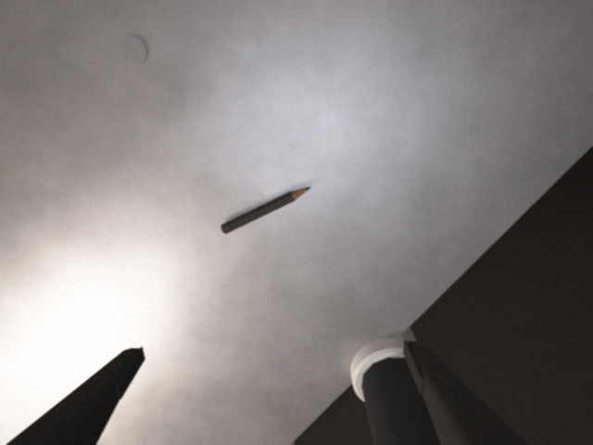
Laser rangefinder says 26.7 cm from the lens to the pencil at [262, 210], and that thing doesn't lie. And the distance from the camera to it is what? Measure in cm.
26.7 cm, going by the figure you gave.
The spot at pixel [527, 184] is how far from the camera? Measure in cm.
The depth is 26.7 cm.
